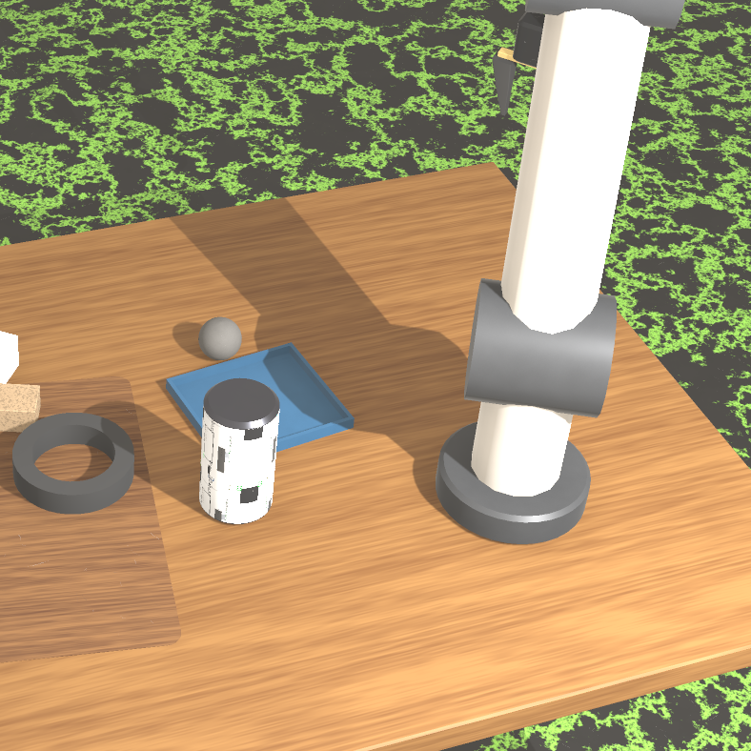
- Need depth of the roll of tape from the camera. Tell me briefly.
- Roughly 1.57 meters from the viewpoint.
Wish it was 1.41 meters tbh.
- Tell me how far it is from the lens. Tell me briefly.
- 1.57 meters.
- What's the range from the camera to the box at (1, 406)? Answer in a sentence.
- It's about 1.65 meters away.
